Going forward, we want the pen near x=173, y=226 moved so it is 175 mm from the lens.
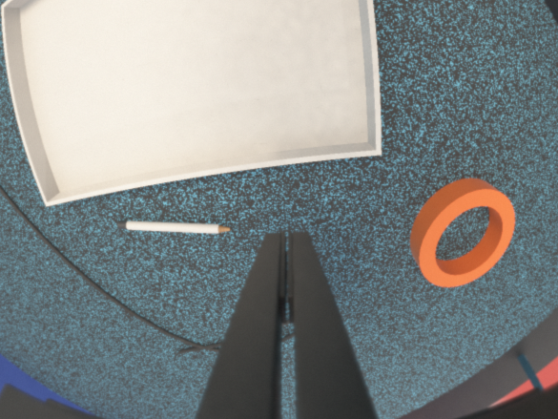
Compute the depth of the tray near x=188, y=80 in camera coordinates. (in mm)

181

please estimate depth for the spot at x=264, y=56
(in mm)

174

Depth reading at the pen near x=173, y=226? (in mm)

233

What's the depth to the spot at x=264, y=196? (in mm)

226

